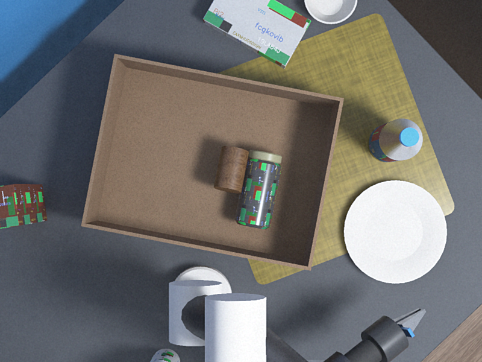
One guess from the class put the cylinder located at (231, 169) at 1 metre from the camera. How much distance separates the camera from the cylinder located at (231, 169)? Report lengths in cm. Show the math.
Actual size: about 7.9 cm
Edges: (227, 191), (235, 147)
Size in the image = sqrt((235 - 227)^2 + (191 - 147)^2) = 45 px
Focal length: about 810 px
Depth = focal length * actual size / size in the image = 810 * 7.9 / 45 = 142.2 cm
